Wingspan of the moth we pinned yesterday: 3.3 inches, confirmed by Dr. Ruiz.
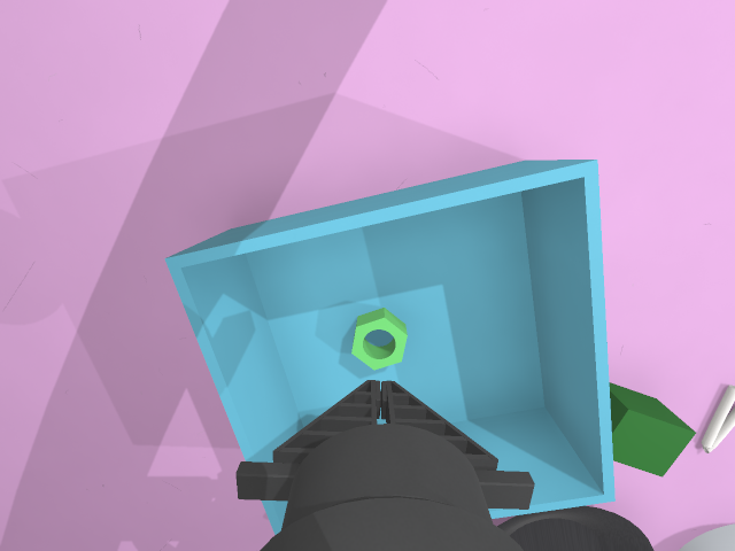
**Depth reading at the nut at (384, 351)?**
About 9.5 inches

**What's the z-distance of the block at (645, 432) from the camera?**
About 9 inches

